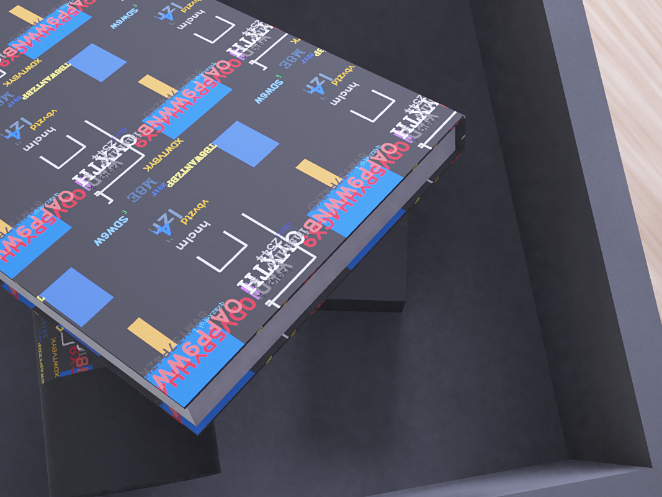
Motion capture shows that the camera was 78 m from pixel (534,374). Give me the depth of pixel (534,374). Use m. It looks closer to 0.407 m, so I'd double-check that 78 m.
